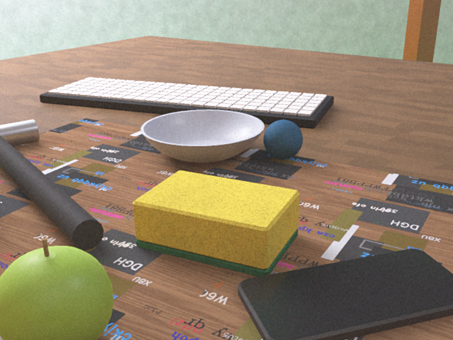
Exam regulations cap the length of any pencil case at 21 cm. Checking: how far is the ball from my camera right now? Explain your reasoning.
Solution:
Actual span ≈ 4.1 cm
Edges: (263, 139), (302, 139)
Apparent span = 302 − 263 = 39 px
Focal length ≈ 530 px
Depth = focal length × actual span ÷ apparent span = 530 × 4.1 ÷ 39 = 55.7 cm
